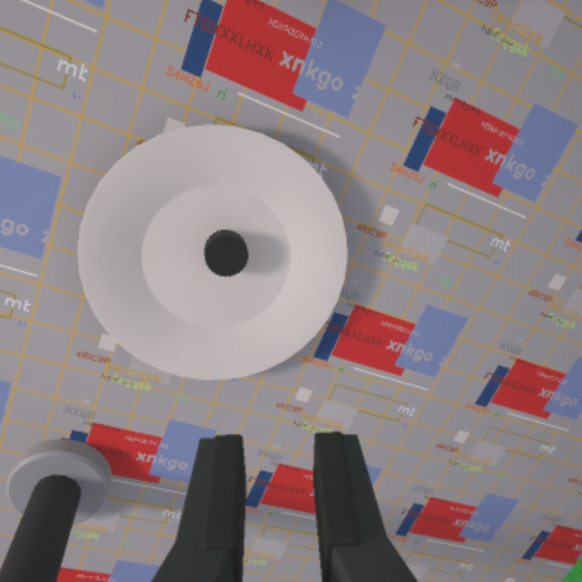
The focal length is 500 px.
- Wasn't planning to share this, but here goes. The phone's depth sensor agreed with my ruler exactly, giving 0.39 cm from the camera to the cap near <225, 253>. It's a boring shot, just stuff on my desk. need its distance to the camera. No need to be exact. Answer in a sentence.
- It looks closer to 0.39 m, so I'd double-check that 0.39 cm.
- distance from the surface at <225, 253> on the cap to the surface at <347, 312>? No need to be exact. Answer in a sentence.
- I get 0.13 m.
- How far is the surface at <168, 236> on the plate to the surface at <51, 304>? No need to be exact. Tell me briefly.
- 0.11 m or so.
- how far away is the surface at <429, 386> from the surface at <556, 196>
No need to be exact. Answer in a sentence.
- I get 0.21 m.
